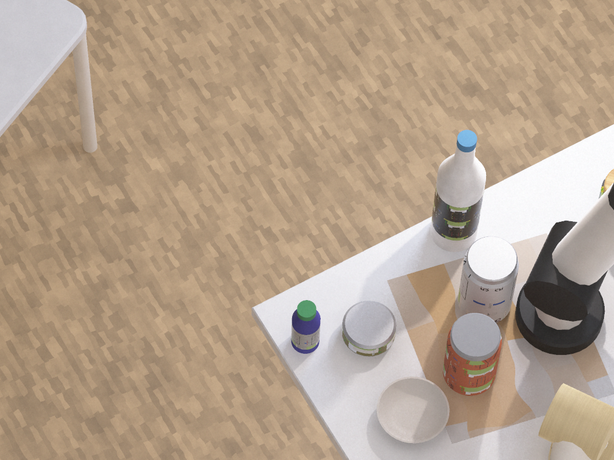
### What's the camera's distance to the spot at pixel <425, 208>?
519 centimetres

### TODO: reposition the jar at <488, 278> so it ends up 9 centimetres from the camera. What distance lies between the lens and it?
407 centimetres

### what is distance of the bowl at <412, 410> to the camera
412 centimetres

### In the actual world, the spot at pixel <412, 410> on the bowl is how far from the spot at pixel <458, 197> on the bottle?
34 centimetres

